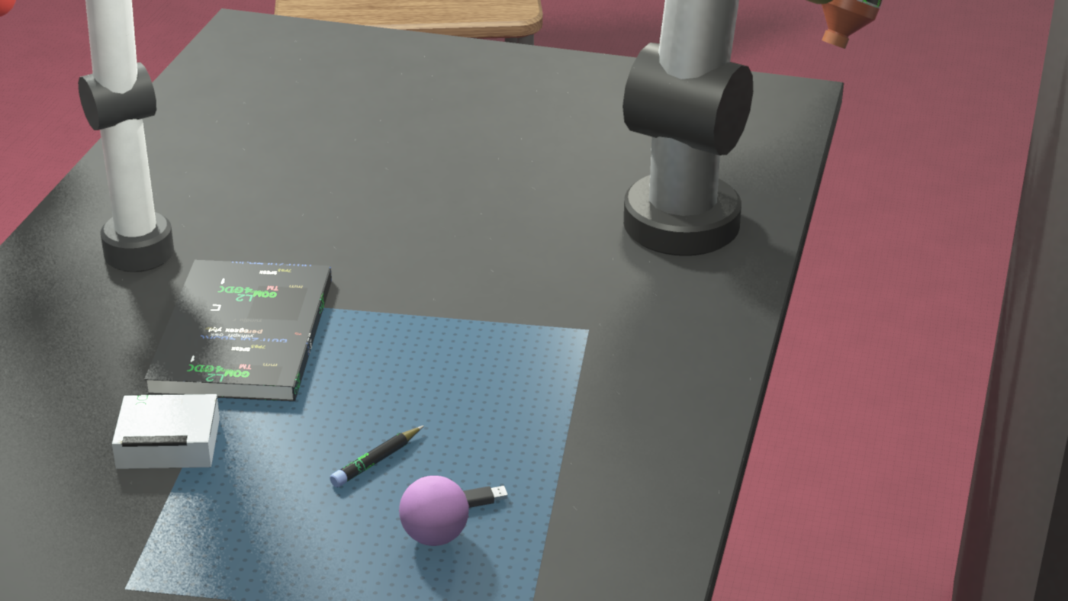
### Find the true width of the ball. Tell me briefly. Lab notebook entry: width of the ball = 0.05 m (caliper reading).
0.05 m

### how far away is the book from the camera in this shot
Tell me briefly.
Depth: 1.57 m.

